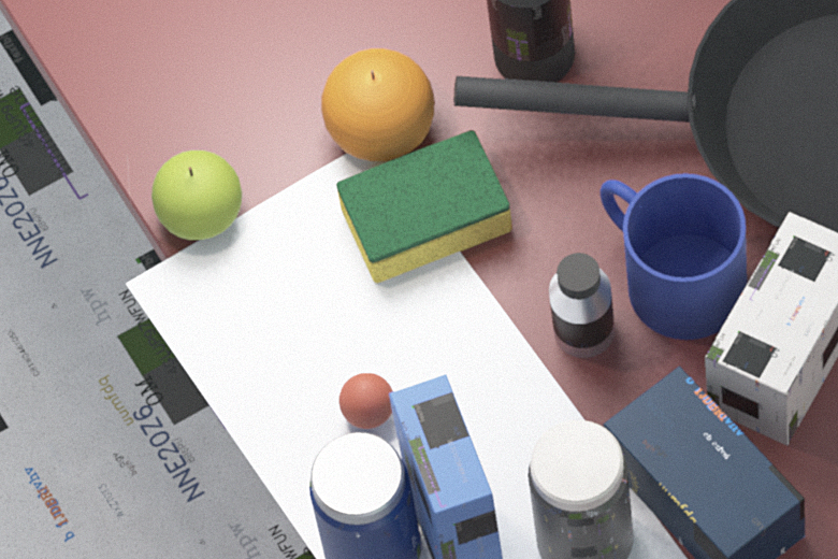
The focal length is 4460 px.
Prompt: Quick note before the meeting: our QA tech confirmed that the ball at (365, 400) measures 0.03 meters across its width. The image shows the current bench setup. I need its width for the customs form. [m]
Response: 0.03 meters

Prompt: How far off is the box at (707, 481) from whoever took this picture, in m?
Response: 2.57 meters

